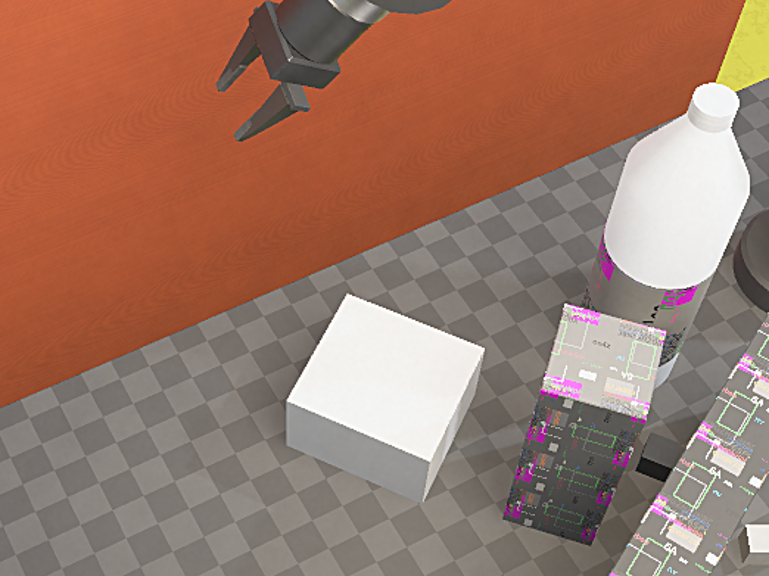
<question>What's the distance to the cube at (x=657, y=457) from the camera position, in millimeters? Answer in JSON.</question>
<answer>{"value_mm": 1078}</answer>
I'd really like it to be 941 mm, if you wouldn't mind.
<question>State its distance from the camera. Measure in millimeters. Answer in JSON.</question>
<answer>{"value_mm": 1078}</answer>
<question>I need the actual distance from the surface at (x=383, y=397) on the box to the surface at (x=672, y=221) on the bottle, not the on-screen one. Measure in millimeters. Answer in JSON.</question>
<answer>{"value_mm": 254}</answer>
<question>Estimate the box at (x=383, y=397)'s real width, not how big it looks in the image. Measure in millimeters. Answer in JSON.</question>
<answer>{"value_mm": 129}</answer>
